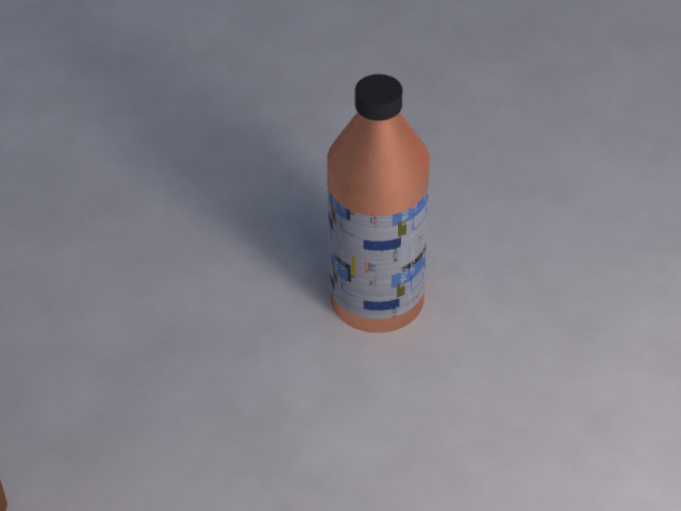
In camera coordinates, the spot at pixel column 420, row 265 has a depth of 106.7 cm.
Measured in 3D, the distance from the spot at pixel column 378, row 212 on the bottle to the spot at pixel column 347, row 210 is 2.2 cm.
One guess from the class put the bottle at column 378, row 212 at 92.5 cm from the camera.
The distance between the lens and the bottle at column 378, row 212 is 100.5 cm.
